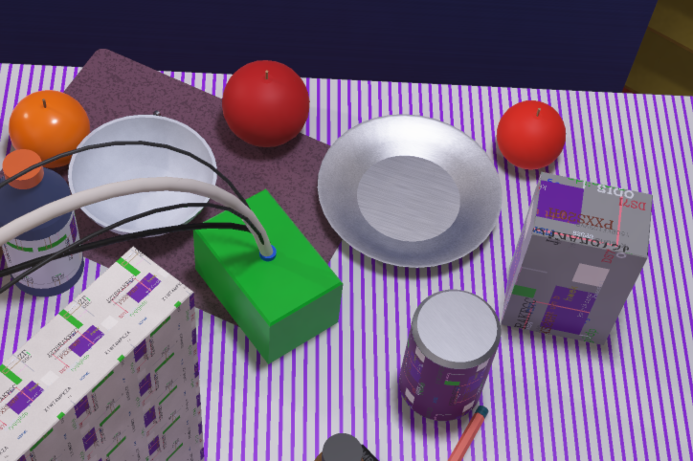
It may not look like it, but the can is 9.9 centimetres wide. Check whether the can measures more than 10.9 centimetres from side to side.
no
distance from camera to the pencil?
Depth: 155.2 centimetres.
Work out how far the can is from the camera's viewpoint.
It's 145.5 centimetres away.
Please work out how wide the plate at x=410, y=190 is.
24.4 centimetres wide.
